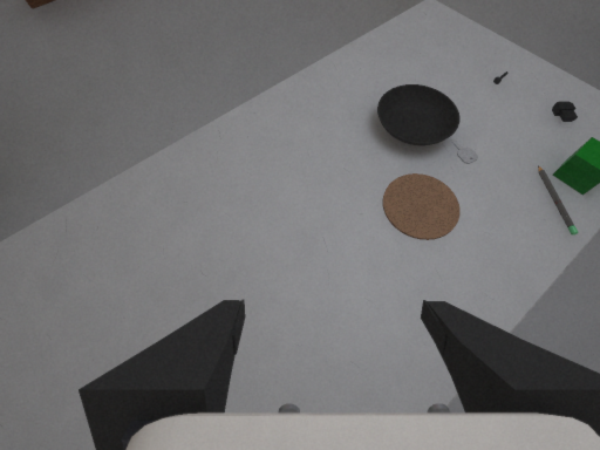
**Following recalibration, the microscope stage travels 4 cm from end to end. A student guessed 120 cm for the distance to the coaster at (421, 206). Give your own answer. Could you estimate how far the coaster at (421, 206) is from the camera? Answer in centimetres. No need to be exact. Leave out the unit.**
45

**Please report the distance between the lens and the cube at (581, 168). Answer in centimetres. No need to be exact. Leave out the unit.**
44

